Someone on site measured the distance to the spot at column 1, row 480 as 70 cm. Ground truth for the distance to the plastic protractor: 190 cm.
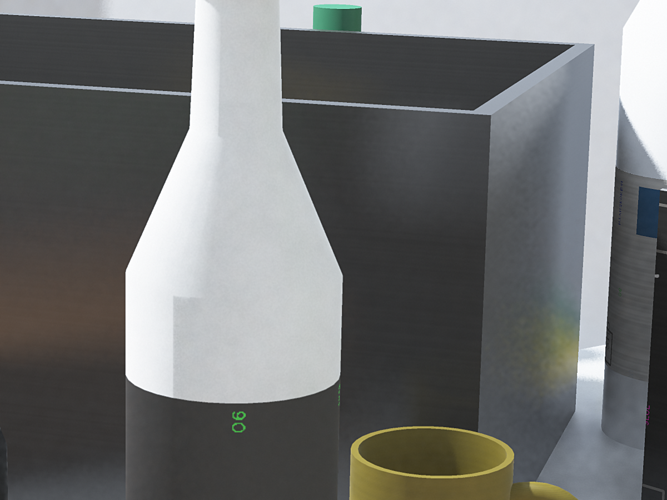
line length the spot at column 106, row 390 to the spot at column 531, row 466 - 26.8 cm.
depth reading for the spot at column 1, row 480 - 70 cm.
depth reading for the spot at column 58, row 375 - 101.2 cm.
